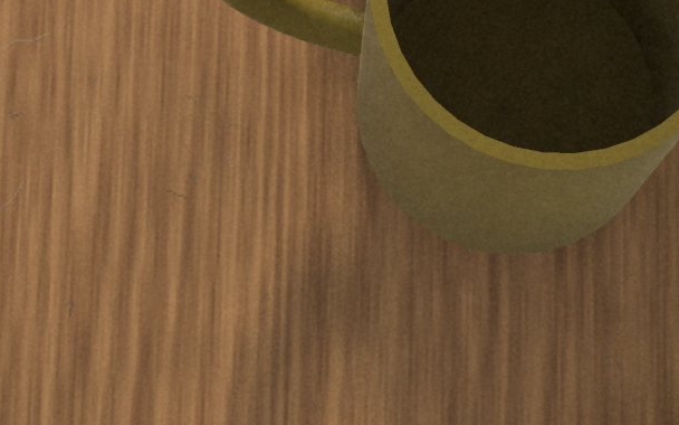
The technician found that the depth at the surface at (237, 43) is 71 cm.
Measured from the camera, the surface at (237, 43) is 71 cm away.
